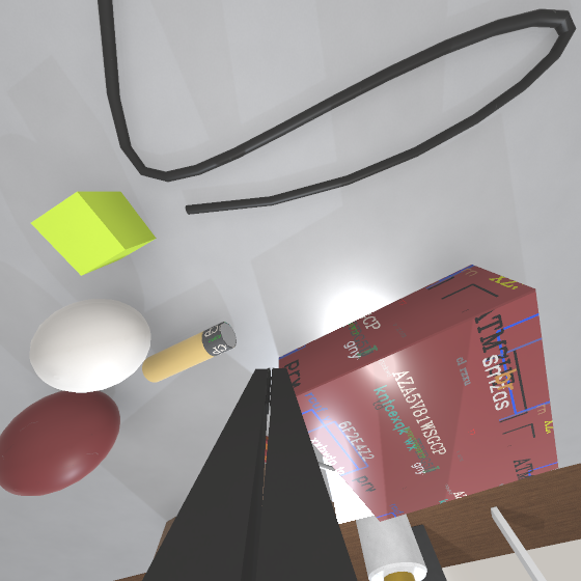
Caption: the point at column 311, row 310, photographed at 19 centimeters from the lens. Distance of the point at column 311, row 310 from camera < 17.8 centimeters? No
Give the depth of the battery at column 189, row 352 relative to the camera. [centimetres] 17.7 centimeters
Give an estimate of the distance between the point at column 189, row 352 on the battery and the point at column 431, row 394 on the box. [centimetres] 18.5 centimeters
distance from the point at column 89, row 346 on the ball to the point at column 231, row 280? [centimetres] 9.5 centimeters
